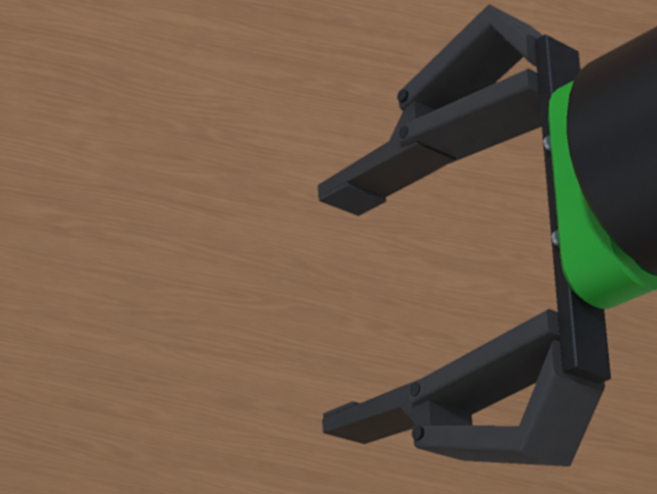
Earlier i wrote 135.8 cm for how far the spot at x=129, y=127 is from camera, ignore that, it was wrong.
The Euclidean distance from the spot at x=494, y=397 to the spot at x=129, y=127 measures 106.6 cm.
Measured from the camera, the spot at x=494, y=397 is 56.1 cm away.
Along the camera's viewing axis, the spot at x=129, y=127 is 158.7 cm out.
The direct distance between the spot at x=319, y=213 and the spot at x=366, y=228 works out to 4.6 cm.
